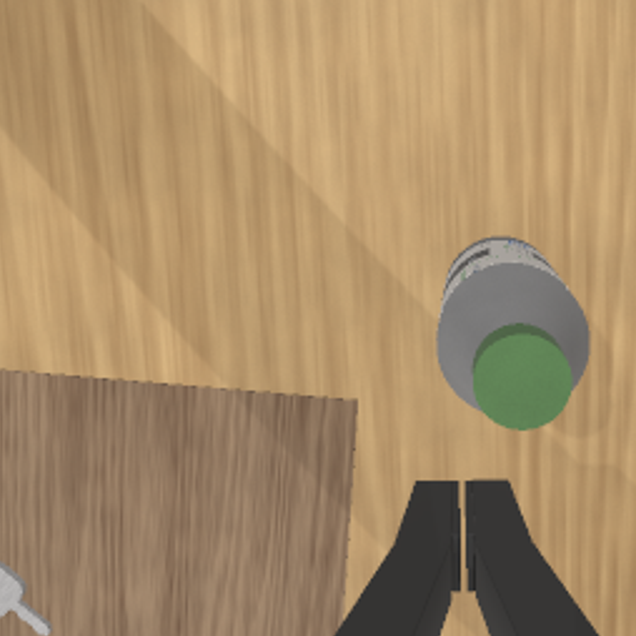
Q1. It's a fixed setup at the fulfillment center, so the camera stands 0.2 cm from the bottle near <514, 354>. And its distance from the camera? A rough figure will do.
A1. About 0.2 m, going by the photo. Is 0.2 cm a typo?

